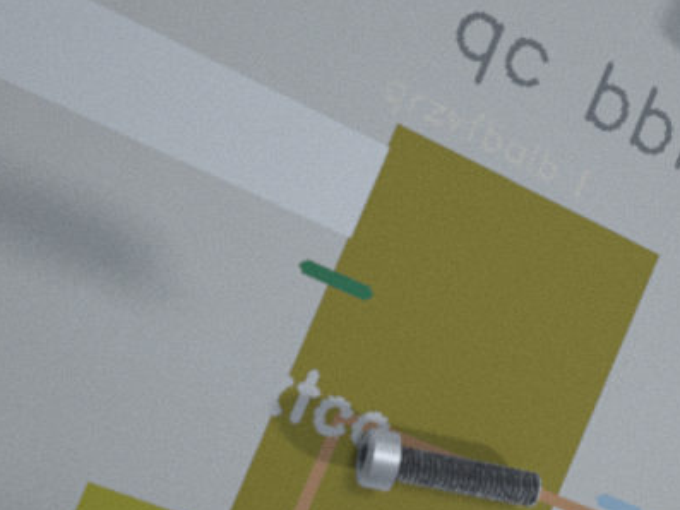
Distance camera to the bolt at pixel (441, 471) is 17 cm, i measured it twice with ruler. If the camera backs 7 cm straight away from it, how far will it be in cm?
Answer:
24 cm
